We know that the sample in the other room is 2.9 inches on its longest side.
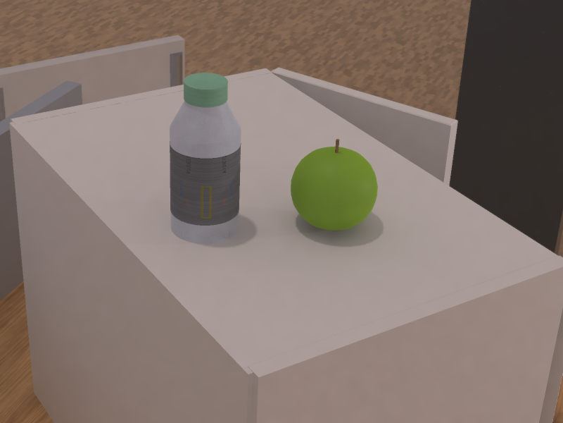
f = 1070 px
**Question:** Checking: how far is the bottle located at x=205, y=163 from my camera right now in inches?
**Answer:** 28.7

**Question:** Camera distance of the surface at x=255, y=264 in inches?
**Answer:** 29.1

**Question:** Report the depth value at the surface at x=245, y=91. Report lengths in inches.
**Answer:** 39.6

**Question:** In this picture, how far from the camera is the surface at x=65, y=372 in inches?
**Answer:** 37.6

